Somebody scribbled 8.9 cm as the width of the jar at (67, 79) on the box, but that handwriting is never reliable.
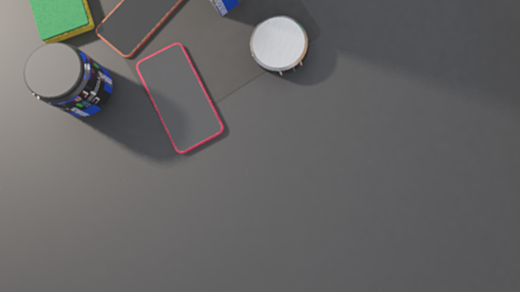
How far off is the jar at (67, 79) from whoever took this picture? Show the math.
Physical size ≈ 8.1 cm
Edges: (54, 106), (82, 51)
Size in the image = √((82 − 54)² + (106 − 51)²) = 62 px
Focal length ≈ 720 px
Distance from the camera = focal length × physical size ÷ size in the image = 720 × 8.1 ÷ 62 = 94.1 cm
